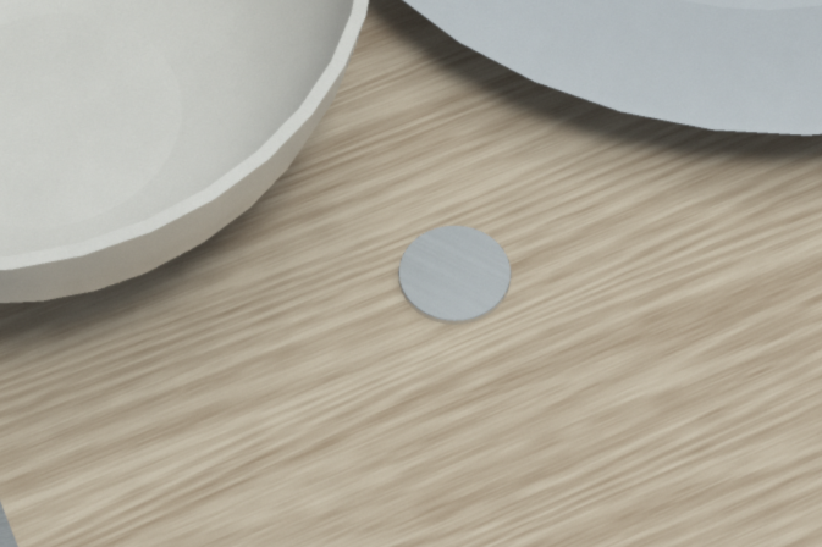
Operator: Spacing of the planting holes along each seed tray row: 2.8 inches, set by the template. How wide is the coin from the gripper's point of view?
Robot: 1 inch
